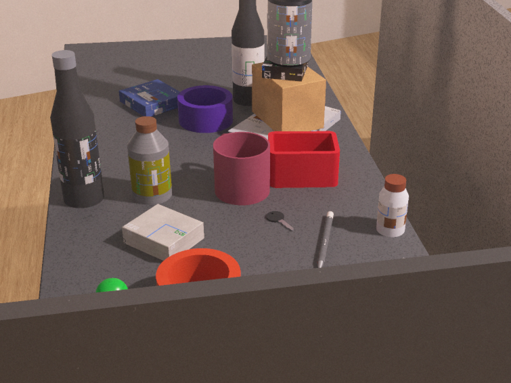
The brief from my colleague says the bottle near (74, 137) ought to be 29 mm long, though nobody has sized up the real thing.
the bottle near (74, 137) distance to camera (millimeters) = 1107
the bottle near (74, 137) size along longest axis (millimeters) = 236
